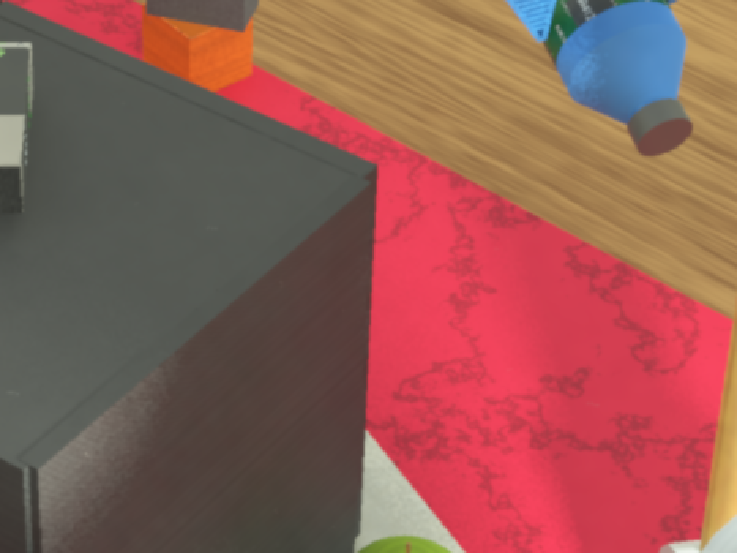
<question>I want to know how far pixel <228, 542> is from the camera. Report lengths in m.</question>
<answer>1.43</answer>
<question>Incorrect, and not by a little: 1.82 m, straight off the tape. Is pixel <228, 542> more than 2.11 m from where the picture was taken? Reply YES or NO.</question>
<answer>NO</answer>
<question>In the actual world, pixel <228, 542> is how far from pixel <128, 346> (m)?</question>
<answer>0.2</answer>
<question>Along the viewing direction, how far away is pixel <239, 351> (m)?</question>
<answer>1.73</answer>
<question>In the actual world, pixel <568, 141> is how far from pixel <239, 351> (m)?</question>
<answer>1.97</answer>
